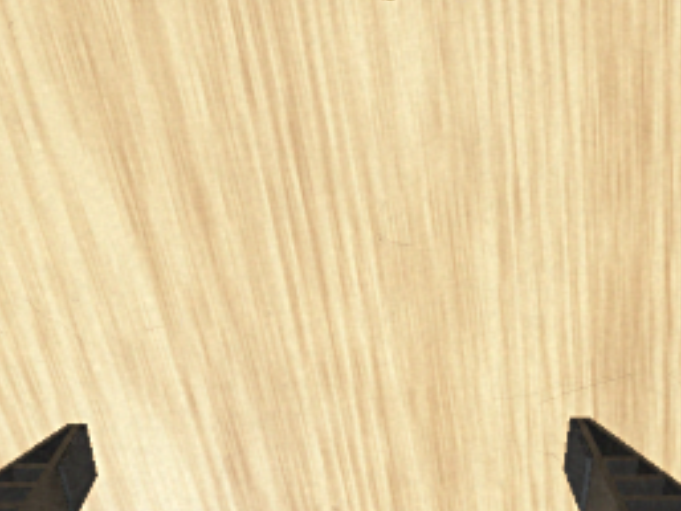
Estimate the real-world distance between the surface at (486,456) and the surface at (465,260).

Approx. 85 mm

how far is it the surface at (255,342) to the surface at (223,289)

Approx. 24 mm

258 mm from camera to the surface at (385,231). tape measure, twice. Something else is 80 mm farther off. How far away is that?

338 mm

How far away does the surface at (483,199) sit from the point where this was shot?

Approx. 255 mm

